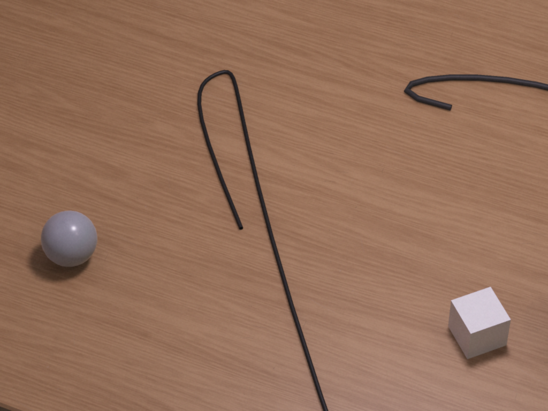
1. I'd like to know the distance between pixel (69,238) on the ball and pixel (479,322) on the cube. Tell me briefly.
Around 31 cm.
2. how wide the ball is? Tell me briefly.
Probably around 4 cm.
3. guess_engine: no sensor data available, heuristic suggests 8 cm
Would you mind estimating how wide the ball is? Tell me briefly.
I'd put it at 4 cm.
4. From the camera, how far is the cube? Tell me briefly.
The depth is 126 cm.
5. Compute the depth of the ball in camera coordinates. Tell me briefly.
Somewhere near 130 cm.
